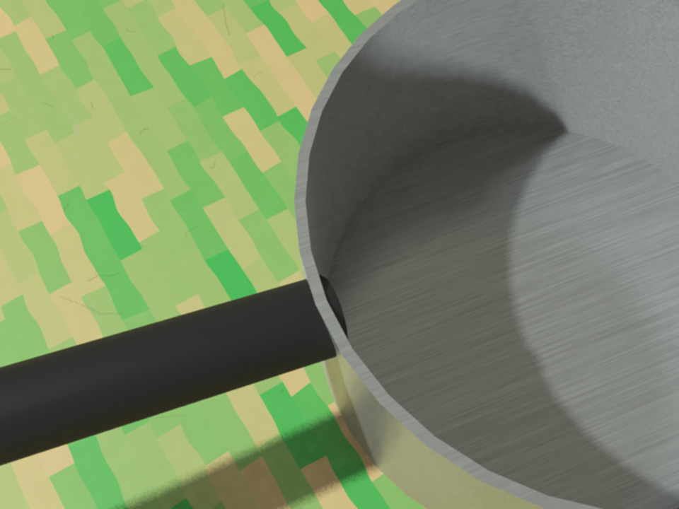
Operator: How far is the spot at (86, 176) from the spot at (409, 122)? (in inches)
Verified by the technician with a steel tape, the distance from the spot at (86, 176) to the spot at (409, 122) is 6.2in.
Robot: 6.2
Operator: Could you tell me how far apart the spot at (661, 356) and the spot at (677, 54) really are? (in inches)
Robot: 5
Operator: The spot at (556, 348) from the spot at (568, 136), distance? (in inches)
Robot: 4.3
